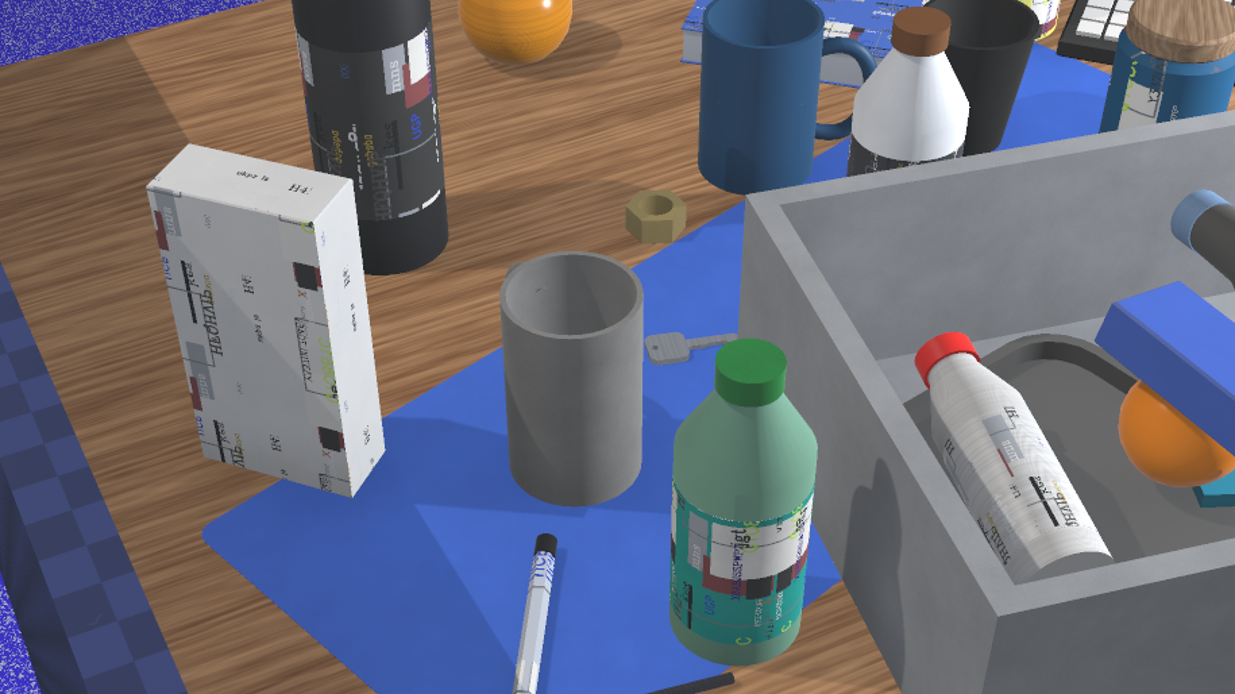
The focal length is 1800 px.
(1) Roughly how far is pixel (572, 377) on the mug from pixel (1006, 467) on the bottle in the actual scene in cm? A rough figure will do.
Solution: Looks like 21 centimeters.
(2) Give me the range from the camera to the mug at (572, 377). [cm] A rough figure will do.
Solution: It's roughly 86 centimeters from the lens.
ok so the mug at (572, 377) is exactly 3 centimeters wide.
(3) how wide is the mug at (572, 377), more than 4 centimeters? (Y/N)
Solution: N.
